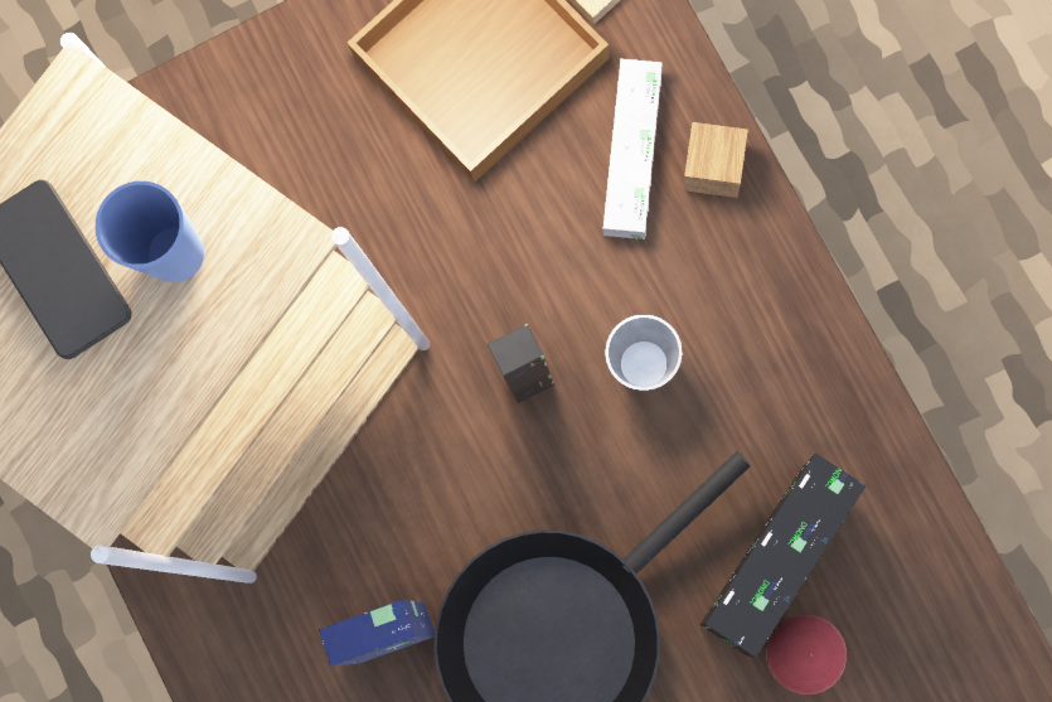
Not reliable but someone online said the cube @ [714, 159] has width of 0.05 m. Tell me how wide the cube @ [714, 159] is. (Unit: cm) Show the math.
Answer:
Depth ≈ 185.8 cm
Edge pixels: (688, 156), (742, 163)
Size in the image = sqrt((742 - 688)^2 + (163 - 156)^2) = 54 px
Focal length ≈ 1710 px
True size = depth * size in the image / focal length = 185.8 * 54 / 1710 = 5.9 cm
